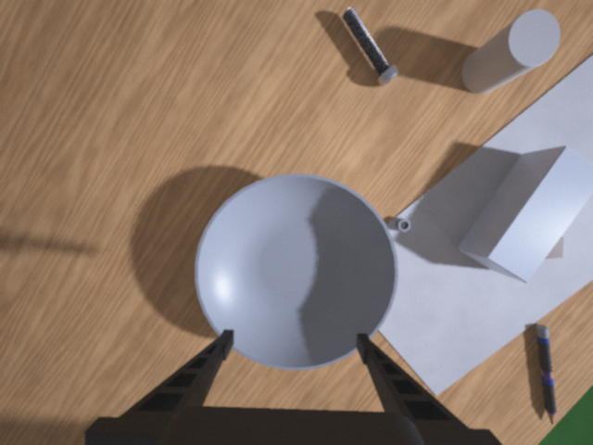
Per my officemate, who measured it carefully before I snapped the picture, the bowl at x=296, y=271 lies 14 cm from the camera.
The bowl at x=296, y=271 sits 14 cm from the camera.
